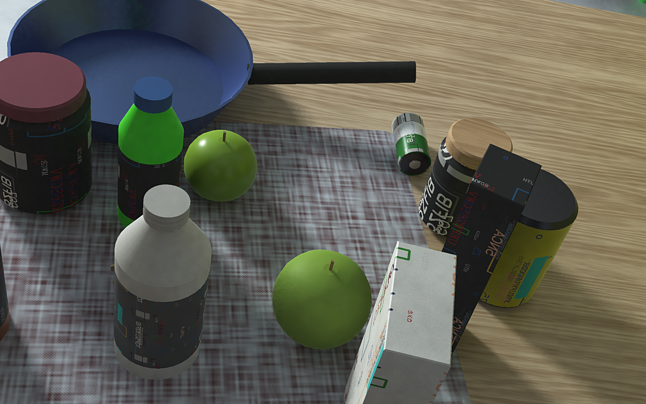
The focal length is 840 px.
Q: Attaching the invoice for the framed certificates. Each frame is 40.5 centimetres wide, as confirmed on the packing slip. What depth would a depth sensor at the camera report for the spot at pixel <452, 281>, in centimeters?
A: 52.1 centimetres.
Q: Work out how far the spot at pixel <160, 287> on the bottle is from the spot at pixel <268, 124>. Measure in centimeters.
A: 34.2 centimetres.
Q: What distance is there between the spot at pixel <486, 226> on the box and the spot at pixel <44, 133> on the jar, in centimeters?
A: 34.8 centimetres.
